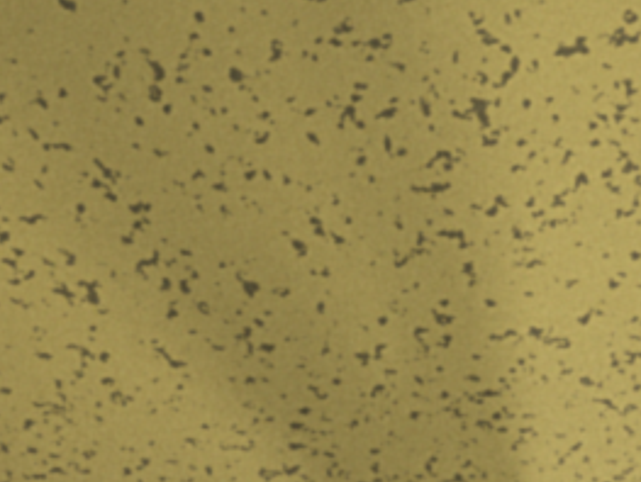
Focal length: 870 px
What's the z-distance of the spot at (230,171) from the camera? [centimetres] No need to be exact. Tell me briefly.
Along the camera's viewing axis, the spot at (230,171) is 7 cm out.
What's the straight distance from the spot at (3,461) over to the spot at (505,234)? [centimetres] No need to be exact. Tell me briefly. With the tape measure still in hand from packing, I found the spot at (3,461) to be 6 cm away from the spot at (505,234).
The distance from the spot at (3,461) to the spot at (505,234) is 6 cm.
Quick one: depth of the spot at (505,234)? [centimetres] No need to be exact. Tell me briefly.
The z-distance from the camera to the spot at (505,234) is 8 cm.
